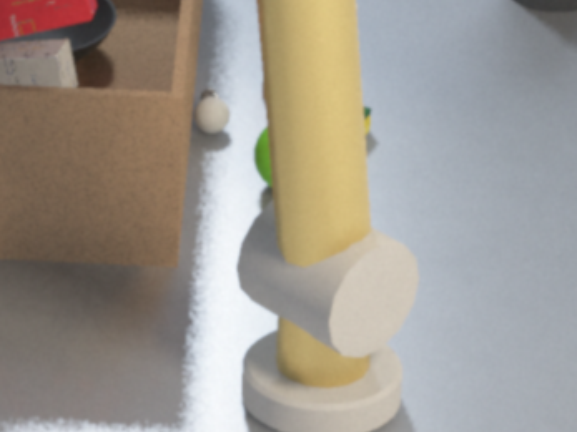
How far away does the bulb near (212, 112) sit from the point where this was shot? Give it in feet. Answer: ~11.3 feet.
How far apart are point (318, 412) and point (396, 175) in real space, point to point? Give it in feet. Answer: ~1.5 feet.
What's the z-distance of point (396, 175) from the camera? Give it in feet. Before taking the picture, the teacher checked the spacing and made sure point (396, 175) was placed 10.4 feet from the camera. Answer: 10.4 feet.
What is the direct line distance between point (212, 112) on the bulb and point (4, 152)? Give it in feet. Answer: ~0.9 feet.
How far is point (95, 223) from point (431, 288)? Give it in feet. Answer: ~0.9 feet.
